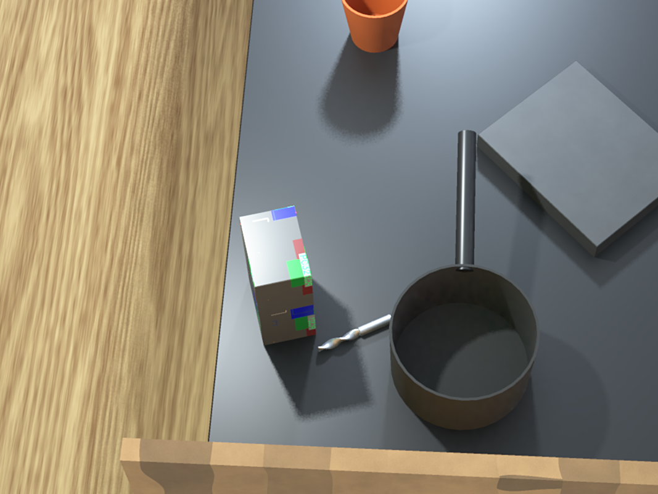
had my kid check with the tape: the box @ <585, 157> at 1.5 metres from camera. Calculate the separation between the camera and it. 1.5 metres
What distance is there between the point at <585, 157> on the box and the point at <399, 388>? 0.3 metres
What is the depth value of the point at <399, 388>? 1.39 metres
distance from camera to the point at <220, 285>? 2.13 metres
